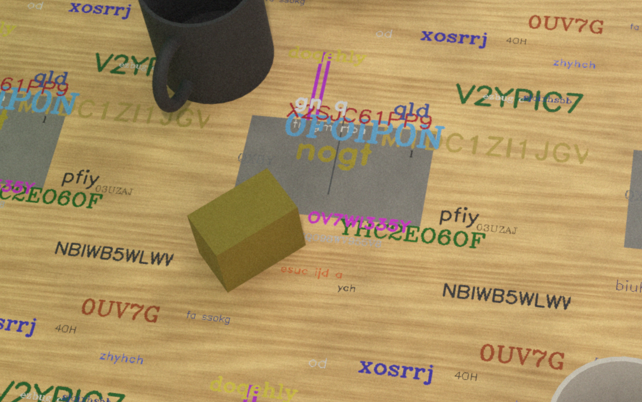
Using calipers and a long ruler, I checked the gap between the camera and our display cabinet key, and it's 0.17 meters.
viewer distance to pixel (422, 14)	1.221 meters
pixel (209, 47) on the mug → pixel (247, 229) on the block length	0.141 meters
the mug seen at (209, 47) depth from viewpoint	1.142 meters
